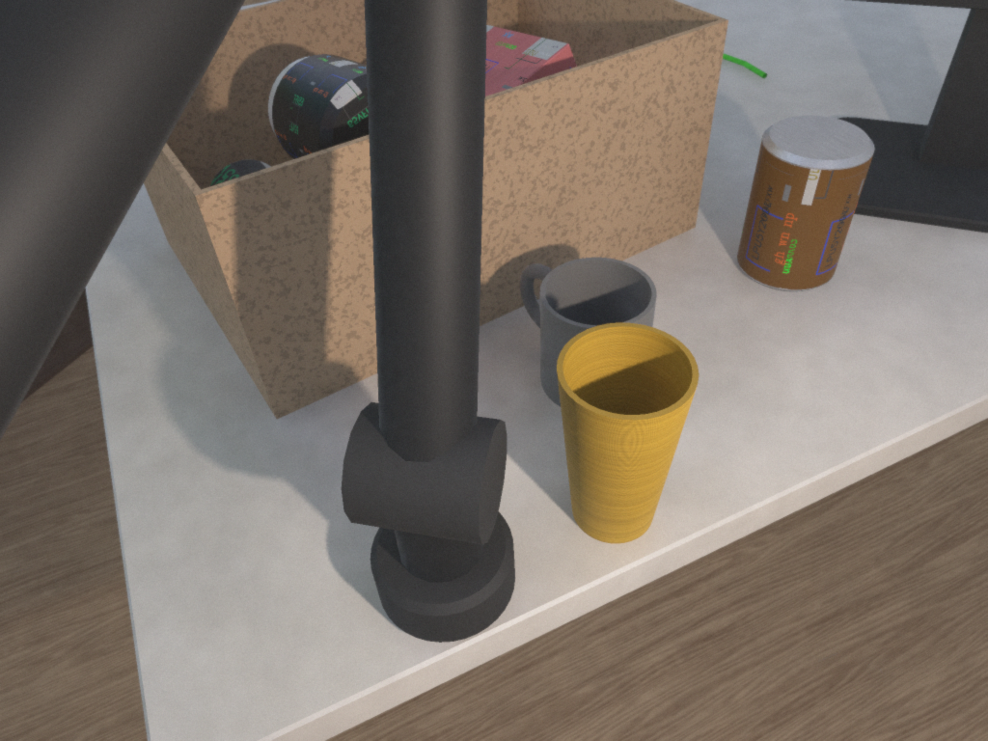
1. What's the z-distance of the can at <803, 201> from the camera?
52.1 cm.
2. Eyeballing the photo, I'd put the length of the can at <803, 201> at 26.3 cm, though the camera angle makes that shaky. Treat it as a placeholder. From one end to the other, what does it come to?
12.5 cm.
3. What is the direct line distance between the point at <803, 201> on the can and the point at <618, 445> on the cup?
27.3 cm.
